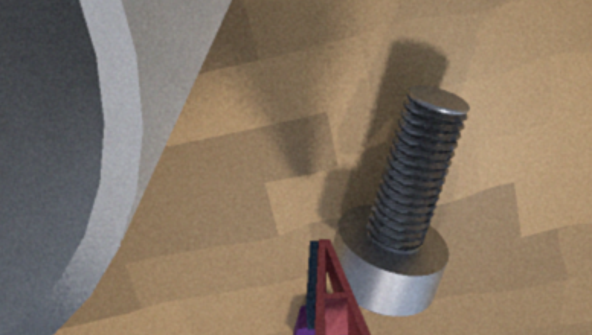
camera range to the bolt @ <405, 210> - 13.2 cm
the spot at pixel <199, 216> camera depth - 16.4 cm
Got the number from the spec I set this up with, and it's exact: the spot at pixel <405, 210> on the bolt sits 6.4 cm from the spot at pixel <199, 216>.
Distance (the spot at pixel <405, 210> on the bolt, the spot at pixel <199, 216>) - 6.4 cm
